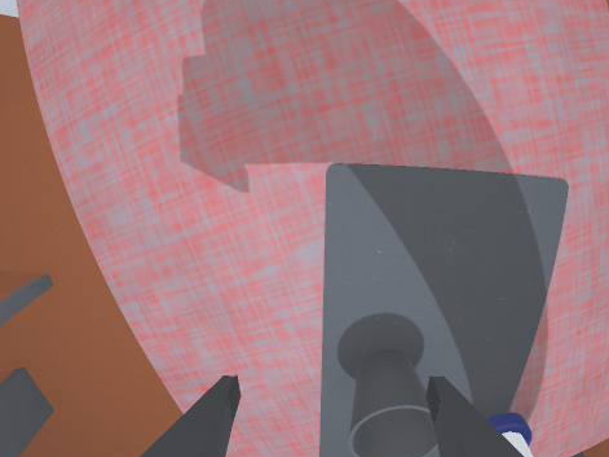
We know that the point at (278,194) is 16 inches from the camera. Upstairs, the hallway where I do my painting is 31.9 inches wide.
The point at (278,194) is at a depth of 16 inches.
